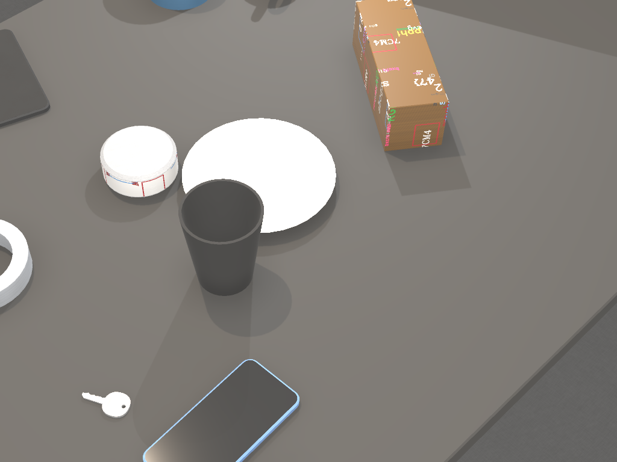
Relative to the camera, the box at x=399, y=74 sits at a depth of 1196 mm.
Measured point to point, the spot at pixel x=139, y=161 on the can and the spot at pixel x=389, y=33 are 337 mm apart.
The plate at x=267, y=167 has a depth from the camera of 1192 mm.
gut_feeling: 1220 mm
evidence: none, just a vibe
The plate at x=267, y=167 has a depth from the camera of 1192 mm.
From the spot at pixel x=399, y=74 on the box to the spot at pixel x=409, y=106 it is 51 mm.
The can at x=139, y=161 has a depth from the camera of 1151 mm.
